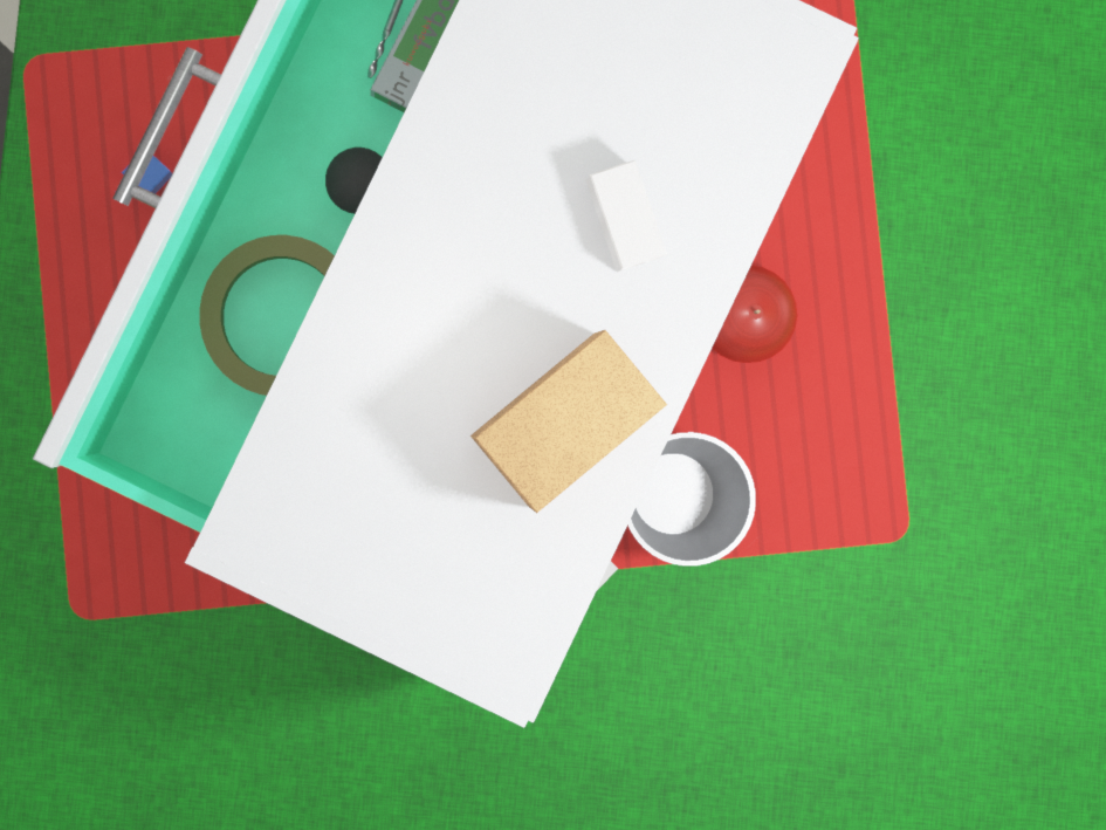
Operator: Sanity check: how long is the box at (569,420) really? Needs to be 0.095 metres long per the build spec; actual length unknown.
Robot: 0.094 metres
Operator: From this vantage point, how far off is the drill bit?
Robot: 1.298 metres
